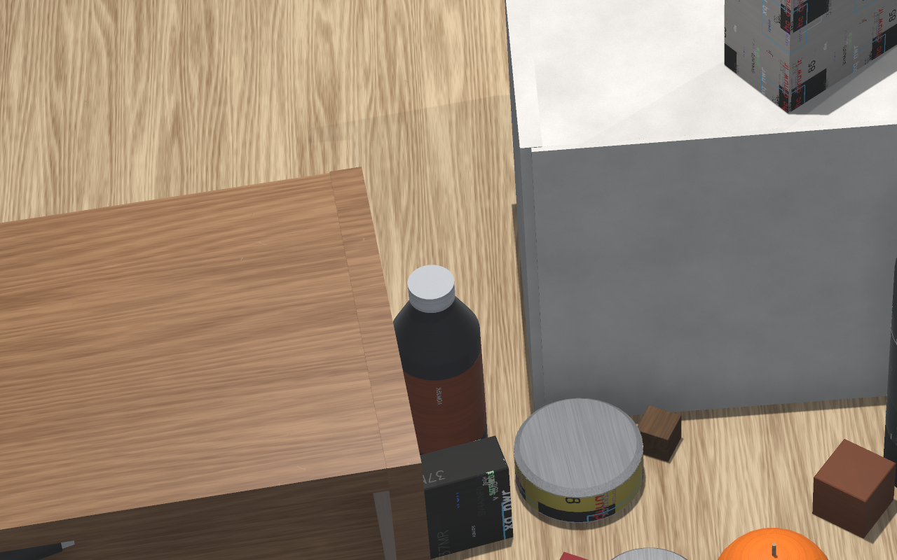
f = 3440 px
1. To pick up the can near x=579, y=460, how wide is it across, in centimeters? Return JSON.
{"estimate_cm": 8}
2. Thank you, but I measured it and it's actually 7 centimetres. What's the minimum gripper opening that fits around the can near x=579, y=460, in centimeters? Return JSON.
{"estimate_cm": 7}
